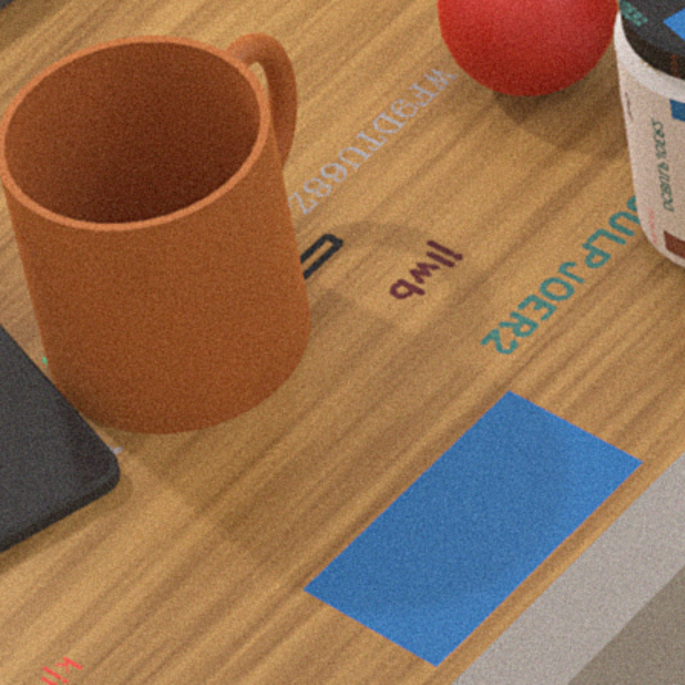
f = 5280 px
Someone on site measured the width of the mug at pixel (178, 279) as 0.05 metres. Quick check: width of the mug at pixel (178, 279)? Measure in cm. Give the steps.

Physical span ≈ 5.0 cm (given)
Answer: 5.0 cm
